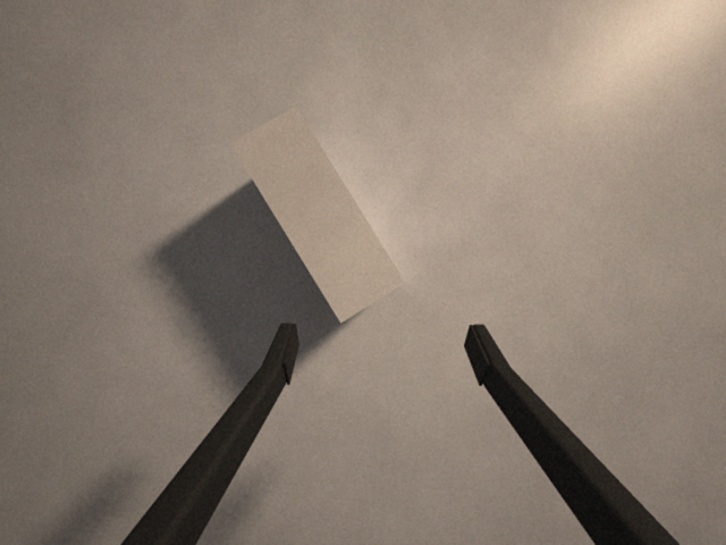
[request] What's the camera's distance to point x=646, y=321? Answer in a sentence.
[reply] It's about 21.6 centimeters away.
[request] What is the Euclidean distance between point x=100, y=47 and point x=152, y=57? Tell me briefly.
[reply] Looks like 3.6 centimeters.
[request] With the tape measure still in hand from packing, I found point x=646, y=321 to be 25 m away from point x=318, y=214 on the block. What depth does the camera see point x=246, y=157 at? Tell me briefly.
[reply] Around 16.1 centimeters.
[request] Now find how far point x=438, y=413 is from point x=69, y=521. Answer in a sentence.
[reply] The distance is about 25.2 centimeters.
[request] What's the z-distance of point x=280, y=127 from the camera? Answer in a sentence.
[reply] It's 16.3 centimeters away.
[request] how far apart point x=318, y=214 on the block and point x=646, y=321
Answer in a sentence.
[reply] About 24.9 centimeters, going by the photo. Is 25 m a typo?
